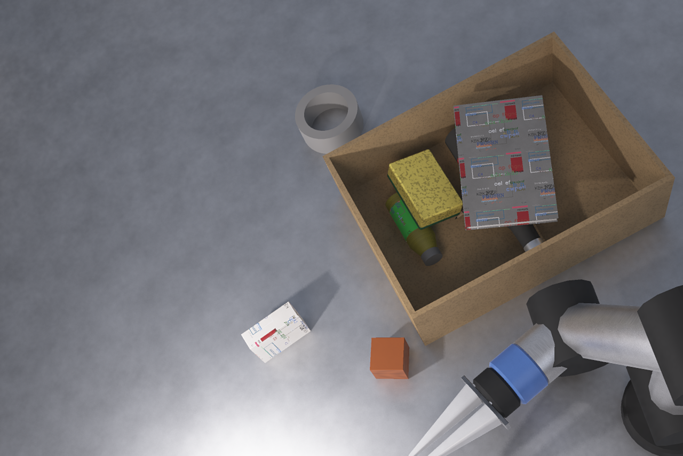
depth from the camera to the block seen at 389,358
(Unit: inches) Approximately 45.6 in.
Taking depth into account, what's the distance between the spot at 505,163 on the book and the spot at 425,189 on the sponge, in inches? Approximately 4.9 in.
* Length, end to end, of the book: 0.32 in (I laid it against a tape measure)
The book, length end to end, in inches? I think there's been a mix-up: it looks like 7.6 in, not 0.32 in.
